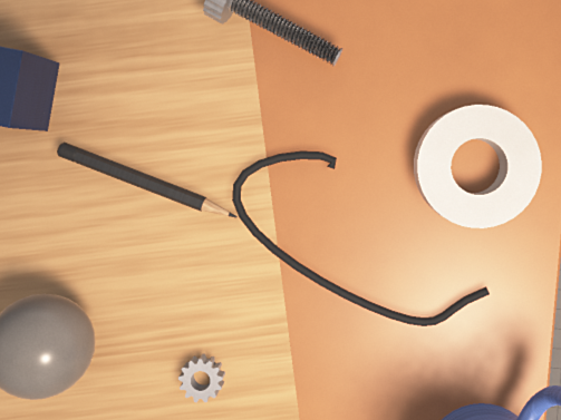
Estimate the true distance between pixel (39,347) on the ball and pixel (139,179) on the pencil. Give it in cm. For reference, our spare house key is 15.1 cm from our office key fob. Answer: 10.3 cm.
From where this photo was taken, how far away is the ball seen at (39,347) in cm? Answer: 34.8 cm.
